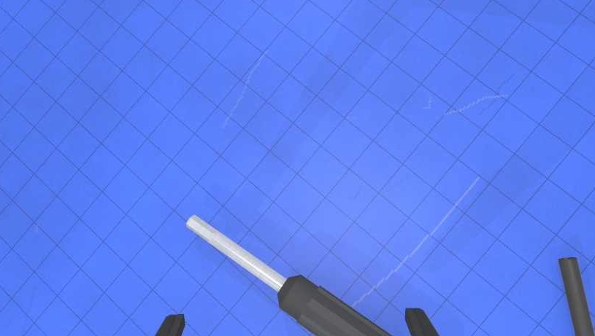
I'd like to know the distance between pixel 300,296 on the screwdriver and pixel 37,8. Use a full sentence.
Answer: Taking depth into account, pixel 300,296 on the screwdriver and pixel 37,8 are 0.155 m apart.
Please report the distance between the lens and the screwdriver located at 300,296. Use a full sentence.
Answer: Measured from the camera, the screwdriver located at 300,296 is 0.135 m away.
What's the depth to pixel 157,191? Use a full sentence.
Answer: The camera sees pixel 157,191 at a depth of 0.159 m.
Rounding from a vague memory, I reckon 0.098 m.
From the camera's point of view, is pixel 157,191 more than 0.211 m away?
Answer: No.
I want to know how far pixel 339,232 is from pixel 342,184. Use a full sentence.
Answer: In the real scene, pixel 339,232 and pixel 342,184 are separated by 0.017 m, point to point.
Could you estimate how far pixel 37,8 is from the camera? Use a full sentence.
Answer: Measured from the camera, pixel 37,8 is 0.174 m away.
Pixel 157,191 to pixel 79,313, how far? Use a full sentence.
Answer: Taking depth into account, pixel 157,191 and pixel 79,313 are 0.053 m apart.
